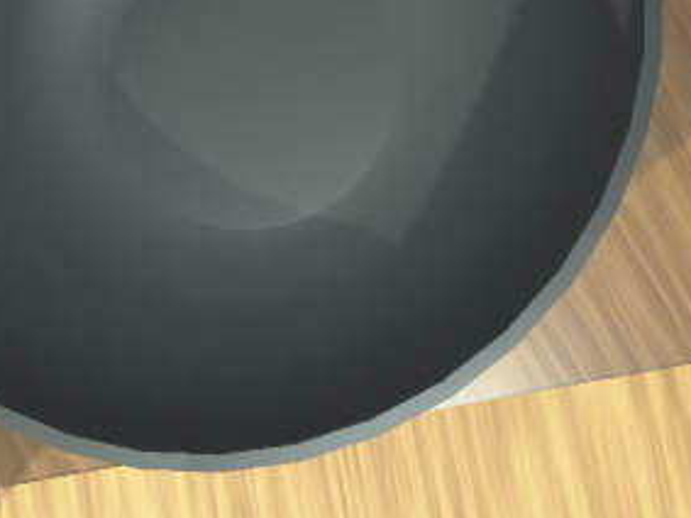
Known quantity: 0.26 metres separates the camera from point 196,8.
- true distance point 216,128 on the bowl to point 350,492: 0.11 metres
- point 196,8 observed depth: 0.26 metres
